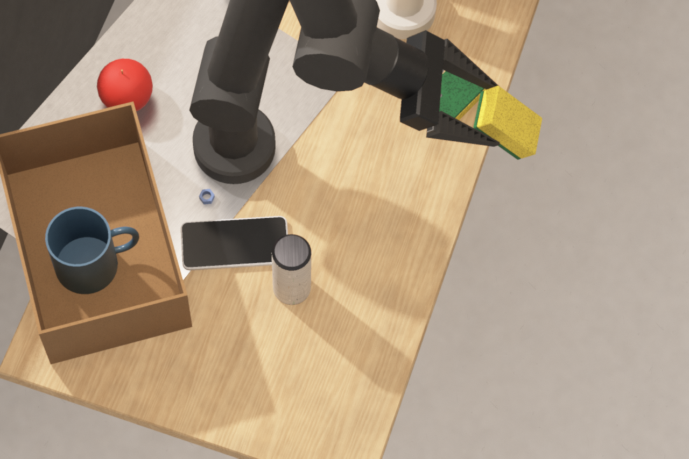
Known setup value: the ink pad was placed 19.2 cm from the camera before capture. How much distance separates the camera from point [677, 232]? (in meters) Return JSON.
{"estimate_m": 3.48}
